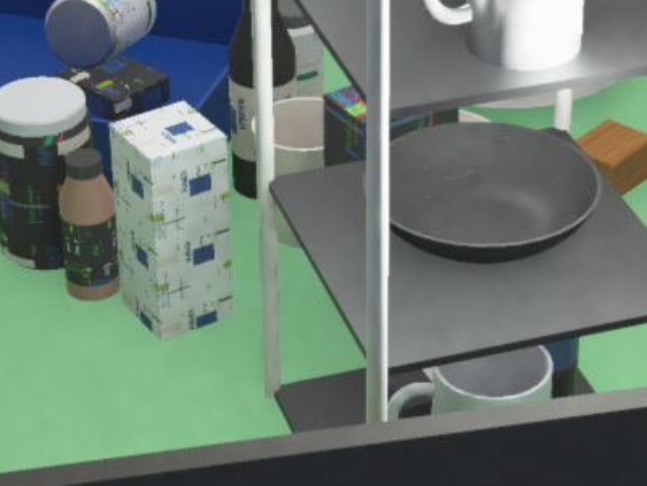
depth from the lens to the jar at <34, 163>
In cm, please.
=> 183 cm.
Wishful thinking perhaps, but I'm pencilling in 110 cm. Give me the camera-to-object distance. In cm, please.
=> 183 cm.
